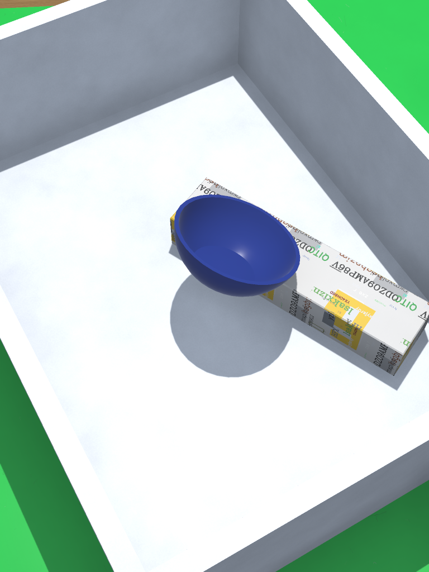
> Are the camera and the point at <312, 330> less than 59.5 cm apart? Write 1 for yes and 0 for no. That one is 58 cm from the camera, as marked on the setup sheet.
1
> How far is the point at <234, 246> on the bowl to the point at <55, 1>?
about 131.8 cm
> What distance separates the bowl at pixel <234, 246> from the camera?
about 57.2 cm
